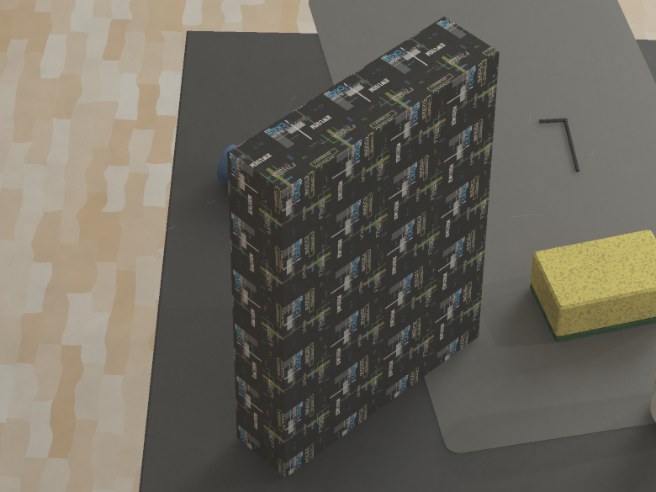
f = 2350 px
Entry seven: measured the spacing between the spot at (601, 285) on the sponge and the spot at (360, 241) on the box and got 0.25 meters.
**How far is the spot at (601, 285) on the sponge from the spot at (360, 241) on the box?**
It comes to 0.25 meters.

